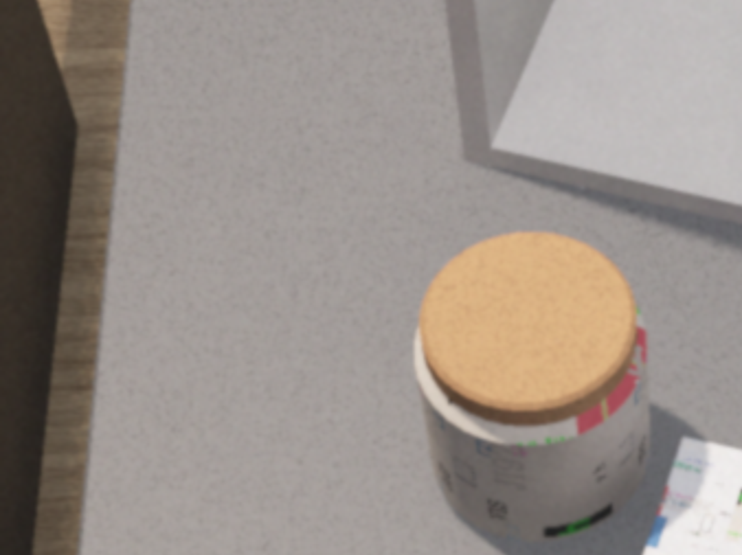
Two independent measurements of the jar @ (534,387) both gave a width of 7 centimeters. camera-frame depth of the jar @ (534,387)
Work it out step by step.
True size ≈ 7.0 cm (from the question)
Edges: (421, 391), (647, 382)
Size in the image = √((647 - 421)² + (391 - 382)²) = 226 px
Focal length ≈ 2550 px
Distance from the camera = focal length × true size / size in the image = 2550 × 7.0 / 226 = 79.0 cm
